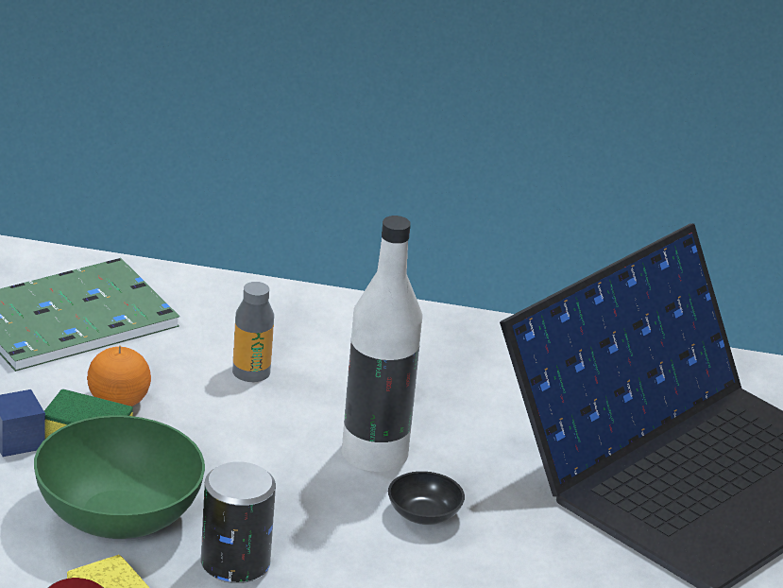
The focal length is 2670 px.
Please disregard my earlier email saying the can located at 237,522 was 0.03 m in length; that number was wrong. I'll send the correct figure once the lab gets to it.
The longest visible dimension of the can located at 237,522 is 0.13 m.
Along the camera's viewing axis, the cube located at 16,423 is 2.95 m out.
